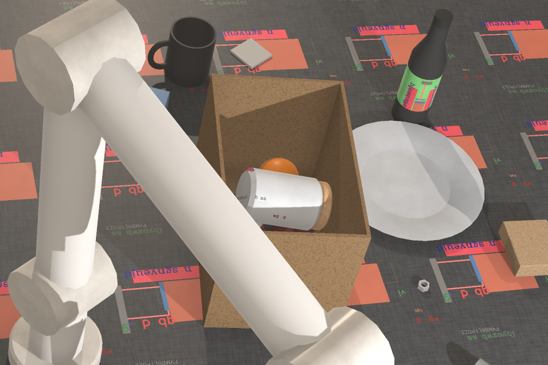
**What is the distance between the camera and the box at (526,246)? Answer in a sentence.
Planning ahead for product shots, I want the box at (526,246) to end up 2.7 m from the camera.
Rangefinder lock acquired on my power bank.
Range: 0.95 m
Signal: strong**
The distance between the lens and the box at (526,246) is 2.3 m.

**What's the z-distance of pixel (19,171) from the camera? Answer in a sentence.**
Pixel (19,171) is at a depth of 2.2 m.

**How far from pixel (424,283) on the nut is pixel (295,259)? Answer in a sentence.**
From pixel (424,283) on the nut to pixel (295,259) it is 0.3 m.

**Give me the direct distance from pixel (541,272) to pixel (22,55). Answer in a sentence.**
The straight-line distance between pixel (541,272) and pixel (22,55) is 1 m.

